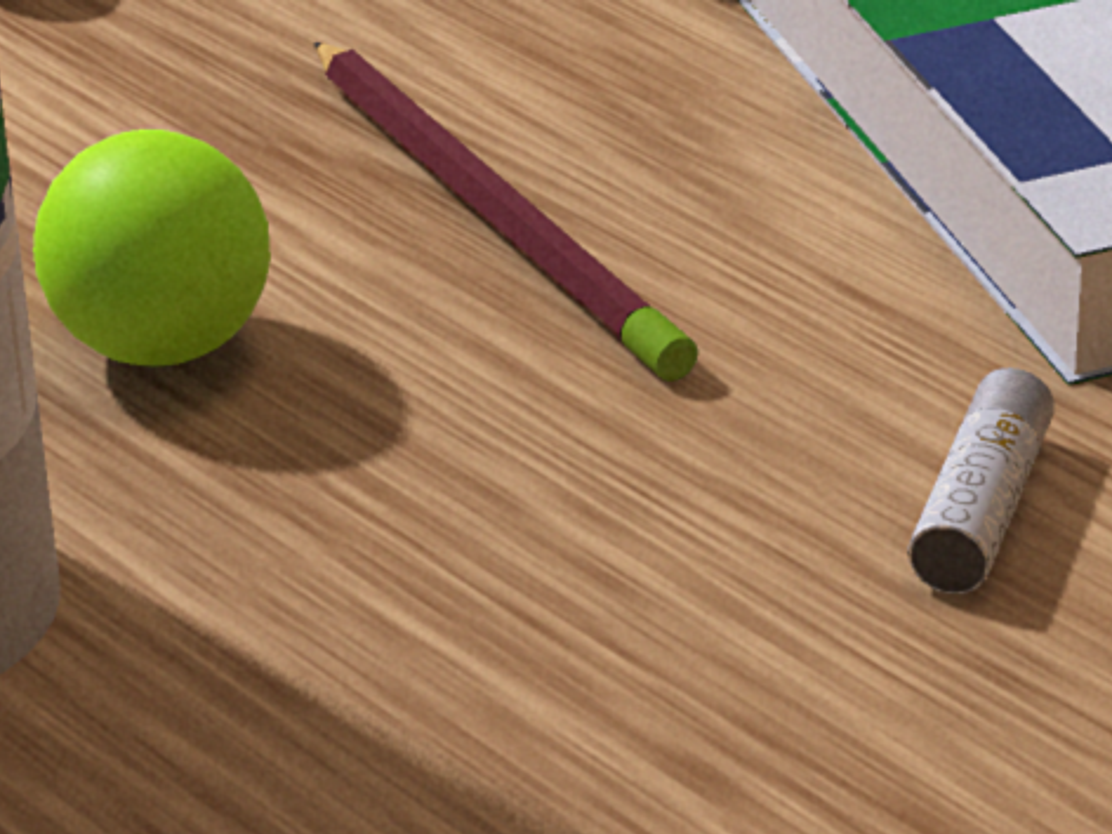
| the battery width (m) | 0.014 |
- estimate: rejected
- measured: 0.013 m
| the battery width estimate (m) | 0.013 |
